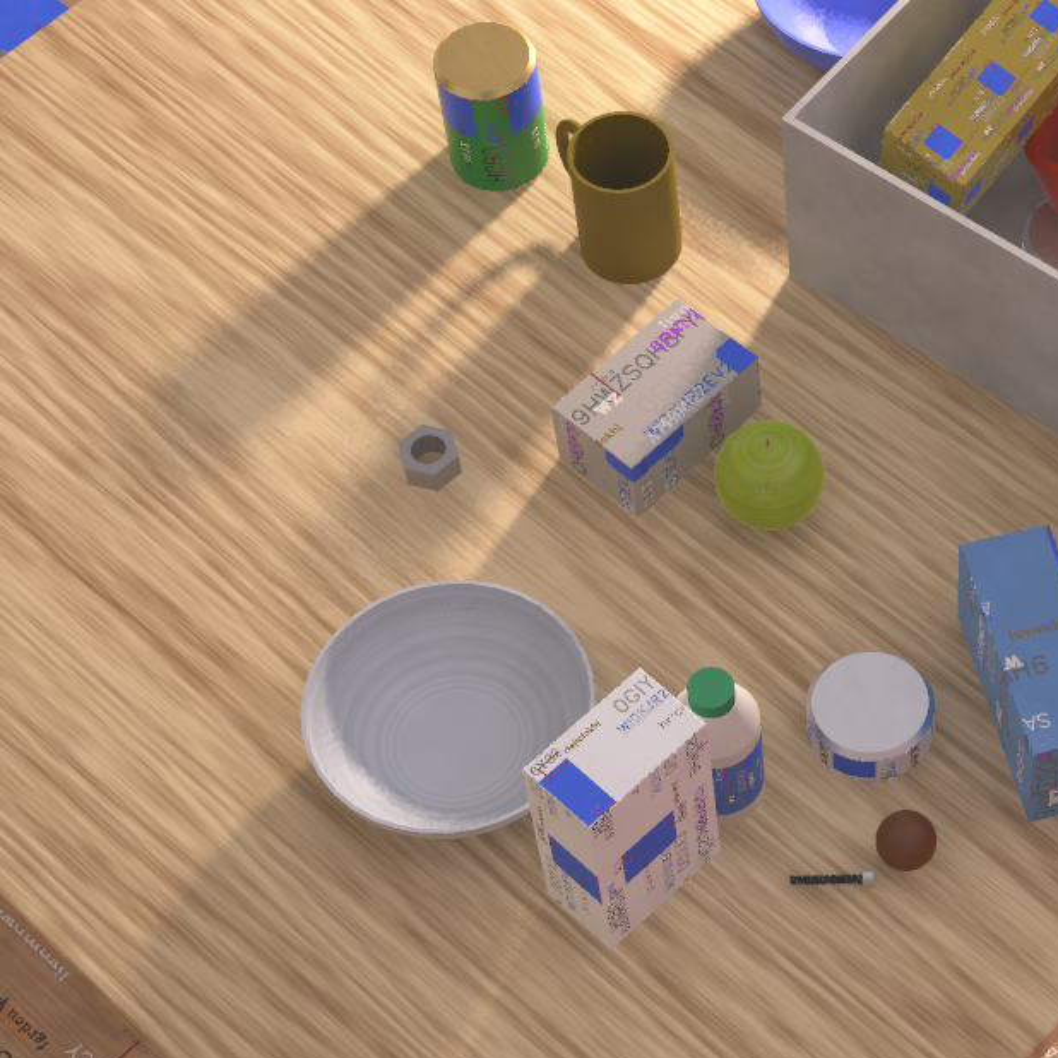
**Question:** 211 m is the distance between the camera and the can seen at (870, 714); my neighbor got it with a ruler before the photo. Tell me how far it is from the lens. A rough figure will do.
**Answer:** I think there's been a mix-up: it looks like 211 cm, not 211 m.

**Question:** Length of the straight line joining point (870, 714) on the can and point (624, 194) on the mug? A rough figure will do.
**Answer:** 43 cm

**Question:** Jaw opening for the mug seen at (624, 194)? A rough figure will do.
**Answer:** 7 cm

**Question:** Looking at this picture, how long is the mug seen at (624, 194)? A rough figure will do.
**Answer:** 12 cm

